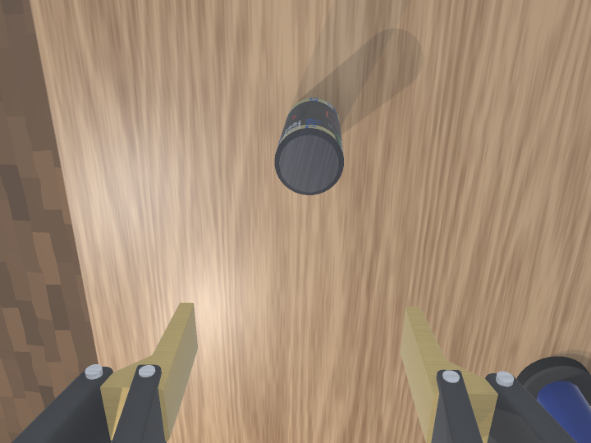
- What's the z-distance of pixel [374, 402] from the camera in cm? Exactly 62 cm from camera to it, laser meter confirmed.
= 62
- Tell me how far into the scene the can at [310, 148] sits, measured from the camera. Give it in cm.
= 35.7
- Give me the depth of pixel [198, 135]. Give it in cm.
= 49.2
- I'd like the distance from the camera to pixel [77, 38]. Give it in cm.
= 46
